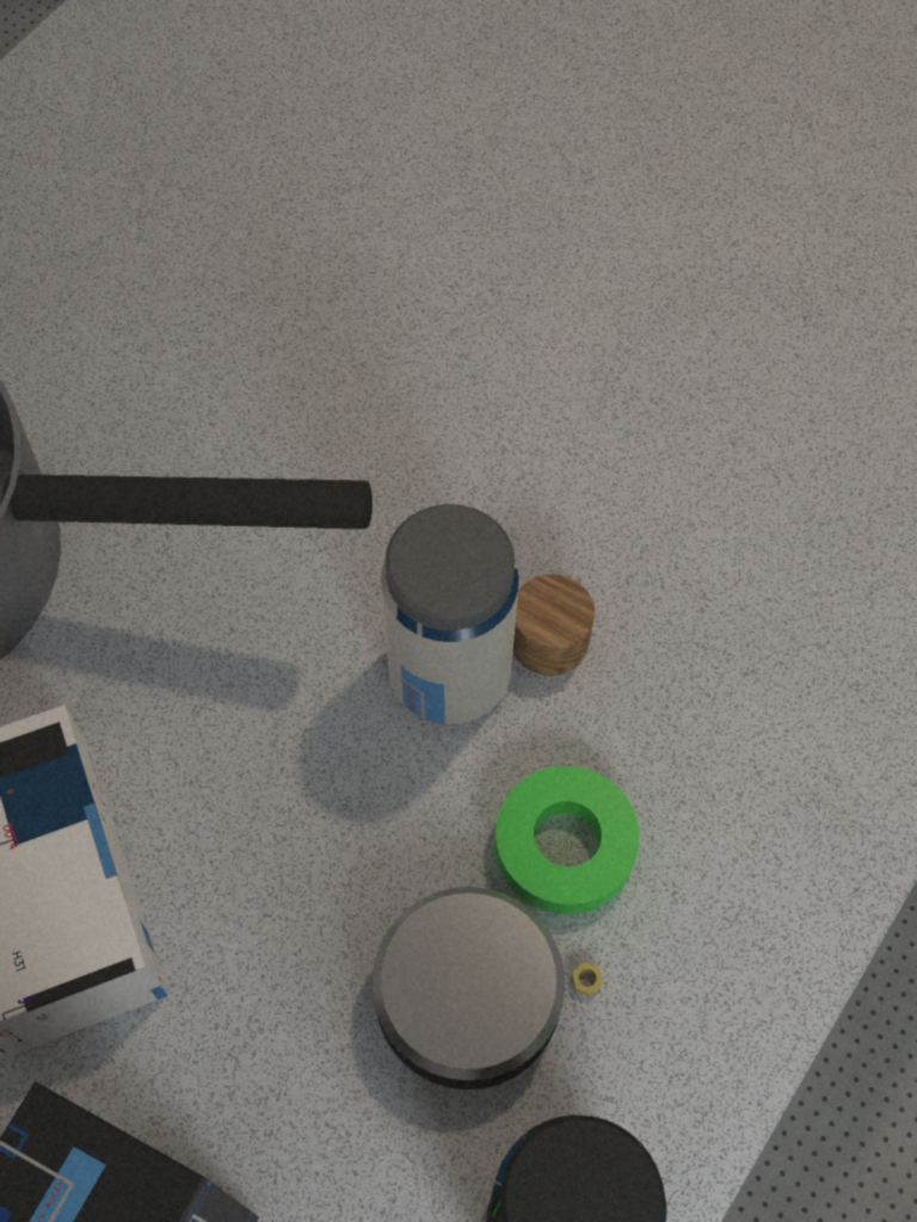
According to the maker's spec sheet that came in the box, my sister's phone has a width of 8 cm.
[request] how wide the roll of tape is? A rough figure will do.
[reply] 7 cm
